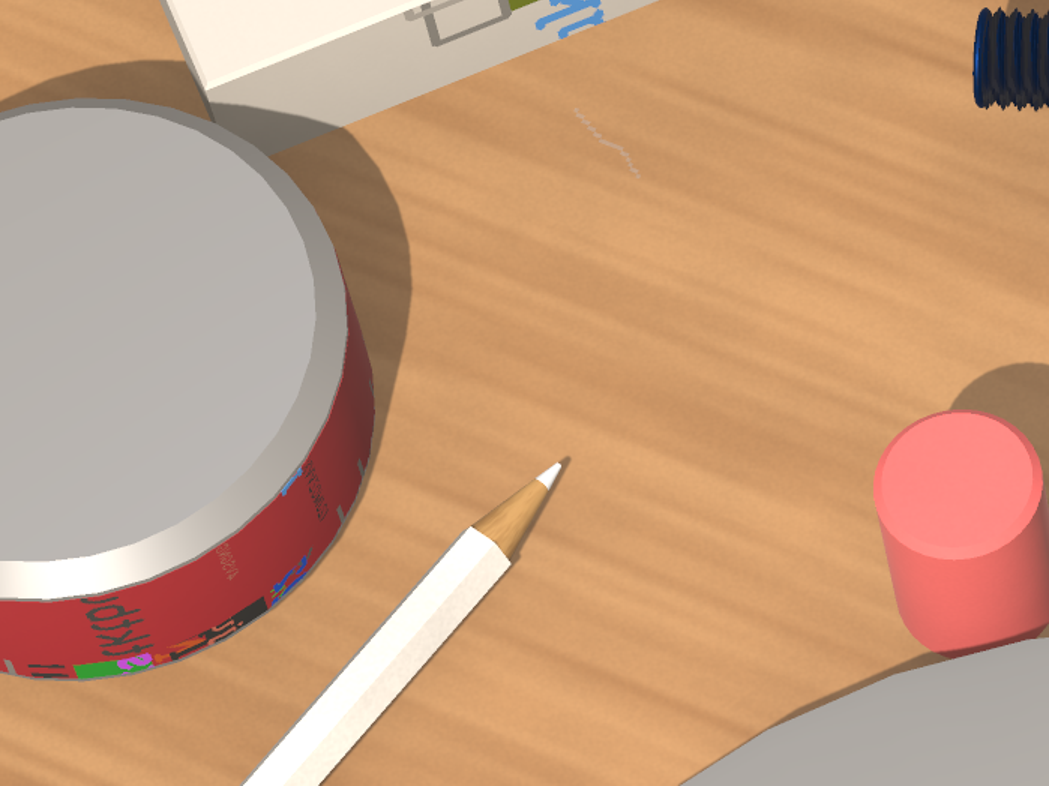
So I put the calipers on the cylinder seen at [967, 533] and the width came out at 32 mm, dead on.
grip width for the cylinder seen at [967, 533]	32 mm
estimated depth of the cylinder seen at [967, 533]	1529 mm
